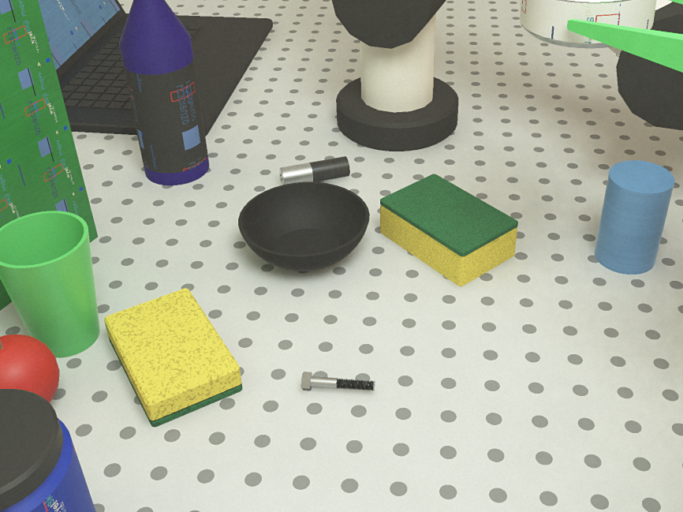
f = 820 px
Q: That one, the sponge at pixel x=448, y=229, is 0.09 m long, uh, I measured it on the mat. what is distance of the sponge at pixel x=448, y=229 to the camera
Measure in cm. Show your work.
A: Actual span = 9.0 cm, as given
Edges: (387, 195), (502, 261)
Span in pixels = sqrt((502 - 387)^2 + (261 - 195)^2) = 133 px
Depth = focal length * actual span / span in pixels = 820 * 9.0 / 133 = 55.5 cm
